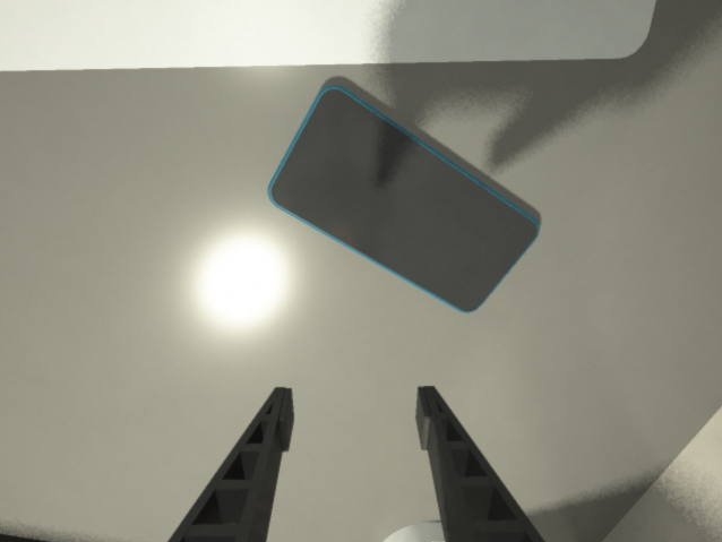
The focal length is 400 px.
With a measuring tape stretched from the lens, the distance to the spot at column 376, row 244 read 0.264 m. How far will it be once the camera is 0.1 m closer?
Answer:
0.164 m
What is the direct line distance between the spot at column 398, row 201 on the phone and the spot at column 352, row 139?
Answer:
0.047 m
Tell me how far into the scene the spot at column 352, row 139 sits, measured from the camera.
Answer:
0.237 m
